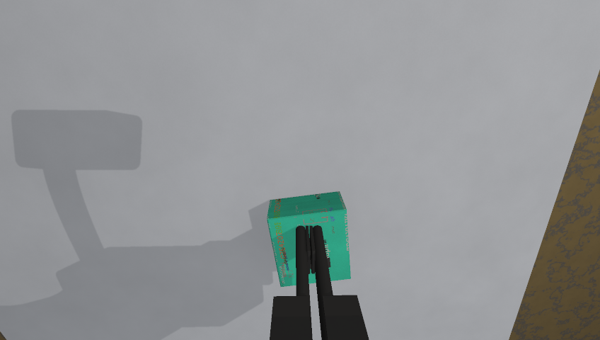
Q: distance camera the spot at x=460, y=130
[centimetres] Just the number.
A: 18.9
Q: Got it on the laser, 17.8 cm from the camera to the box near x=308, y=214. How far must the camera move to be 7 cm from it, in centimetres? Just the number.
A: 10.8
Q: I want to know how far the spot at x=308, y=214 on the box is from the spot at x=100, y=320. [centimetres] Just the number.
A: 24.7
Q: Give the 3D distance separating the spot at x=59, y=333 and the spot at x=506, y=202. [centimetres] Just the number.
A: 44.2
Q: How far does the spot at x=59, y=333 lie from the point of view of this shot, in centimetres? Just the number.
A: 25.5
